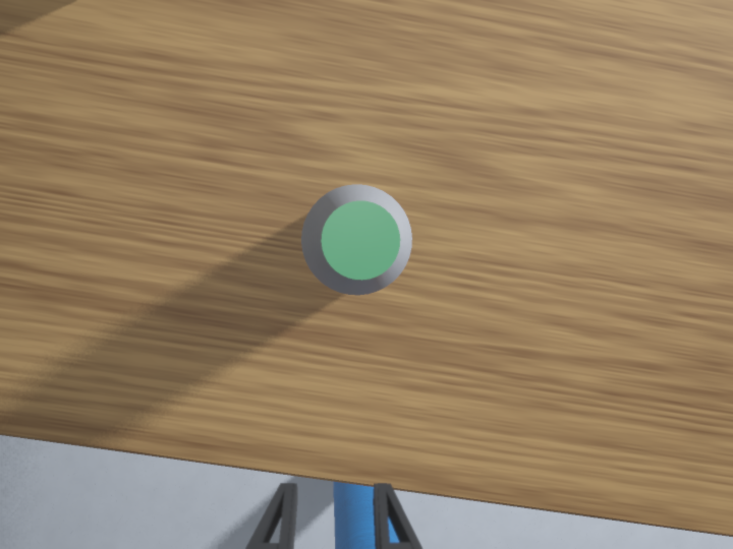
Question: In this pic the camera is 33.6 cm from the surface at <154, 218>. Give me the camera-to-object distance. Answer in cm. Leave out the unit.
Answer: 33.6

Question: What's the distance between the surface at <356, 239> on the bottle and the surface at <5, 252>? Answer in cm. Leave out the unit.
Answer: 20.4

